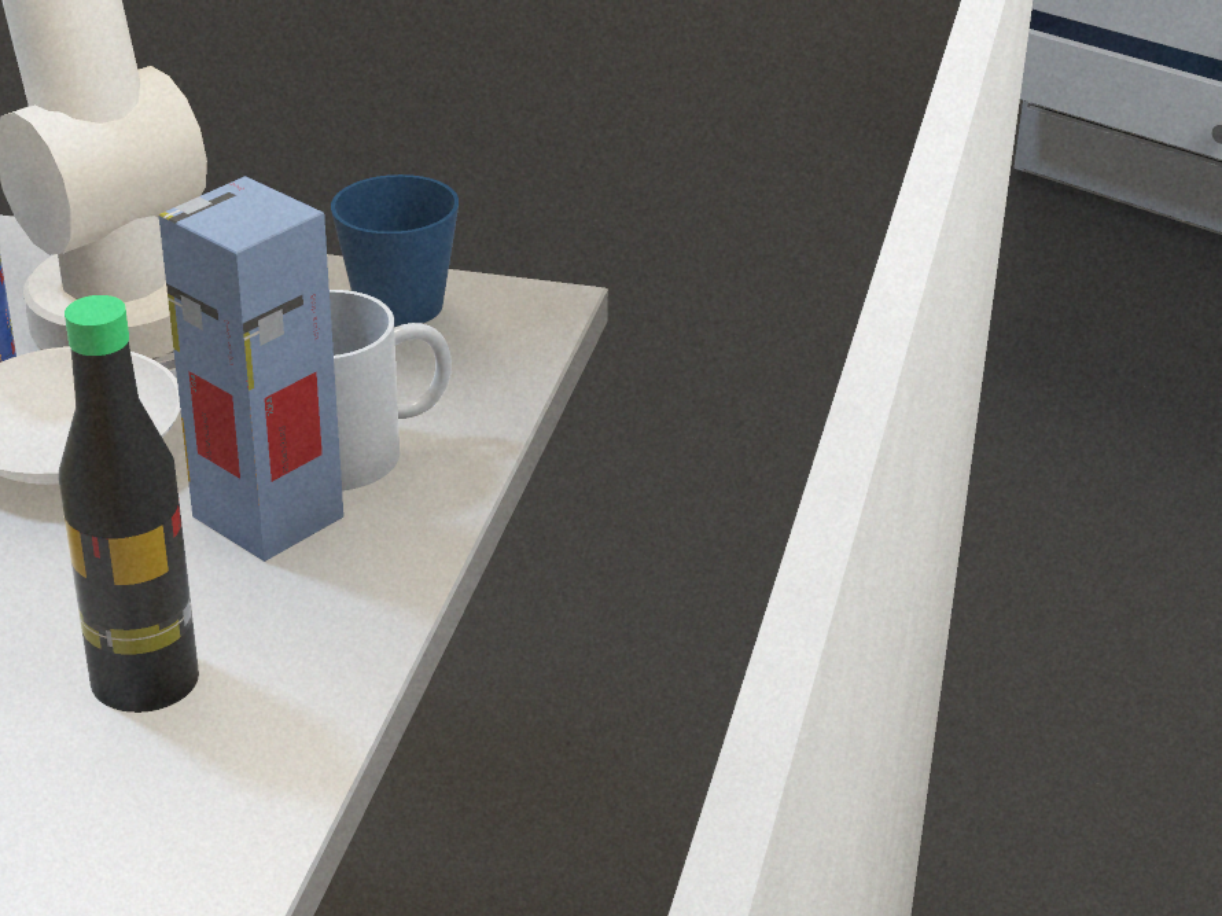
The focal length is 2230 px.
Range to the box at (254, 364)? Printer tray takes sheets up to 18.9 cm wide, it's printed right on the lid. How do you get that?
Physical size ≈ 9.0 cm
Opposite edges: (178, 377), (332, 360)
Size in the image = sqrt((332 - 178)^2 + (377 - 360)^2) = 155 px
Depth = focal length * physical size / size in the image = 2230 * 9.0 / 155 = 129.5 cm
